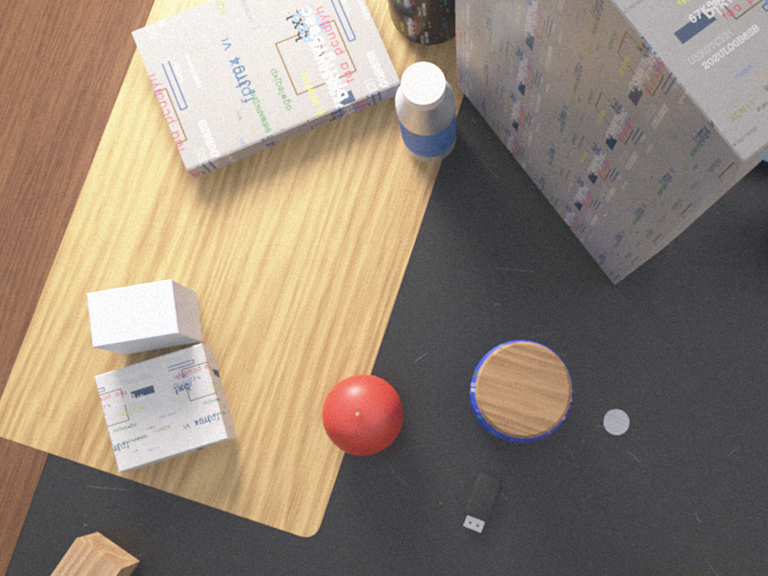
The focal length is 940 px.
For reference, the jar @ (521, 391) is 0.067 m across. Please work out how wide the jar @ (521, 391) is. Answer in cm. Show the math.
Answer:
True size = 6.7 cm (as stated)
Answer: 6.7 cm
